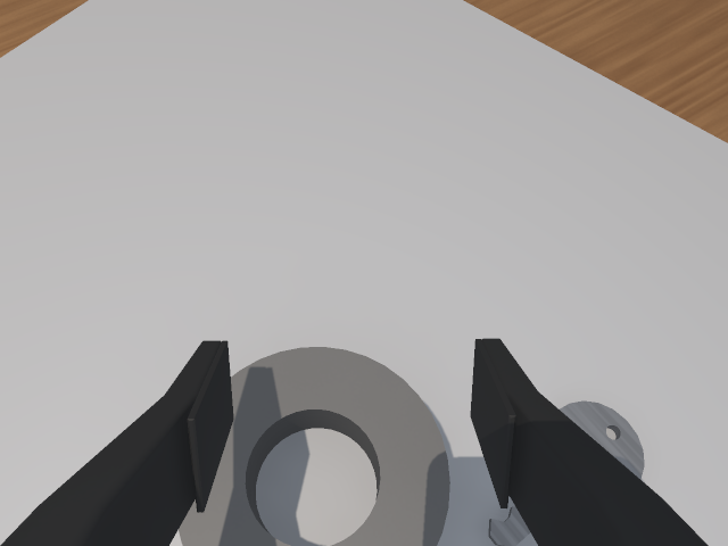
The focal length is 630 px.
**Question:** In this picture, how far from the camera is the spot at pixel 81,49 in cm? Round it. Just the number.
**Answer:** 24

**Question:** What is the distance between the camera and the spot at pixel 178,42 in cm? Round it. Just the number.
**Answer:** 24

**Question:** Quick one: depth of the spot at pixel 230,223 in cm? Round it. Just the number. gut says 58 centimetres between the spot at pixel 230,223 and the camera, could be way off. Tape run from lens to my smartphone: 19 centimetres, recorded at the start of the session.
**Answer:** 20

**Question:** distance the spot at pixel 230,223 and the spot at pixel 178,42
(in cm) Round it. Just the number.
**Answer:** 9

